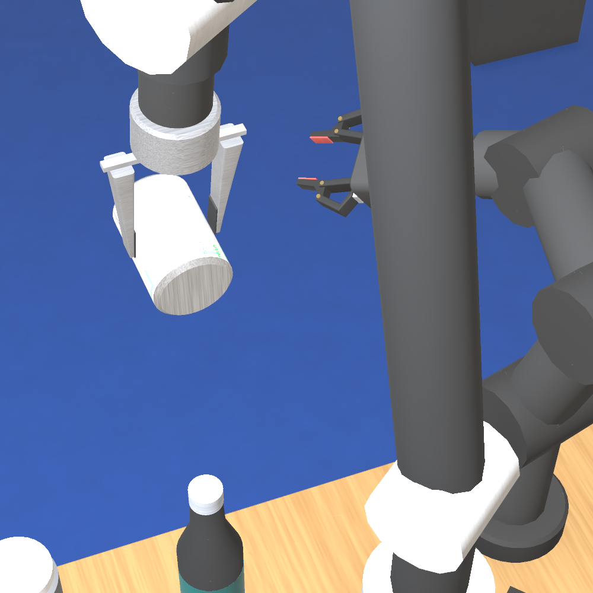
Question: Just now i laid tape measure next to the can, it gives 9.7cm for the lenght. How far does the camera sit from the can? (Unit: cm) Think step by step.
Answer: True size ≈ 9.7 cm (as stated)
Edge pixels: (139, 179), (204, 308)
Size in the image = √((204 − 139)² + (308 − 179)²) = 144 px
Focal length ≈ 1360 px
Distance = focal length × true size ÷ size in the image = 1360 × 9.7 ÷ 144 = 91.6 cm
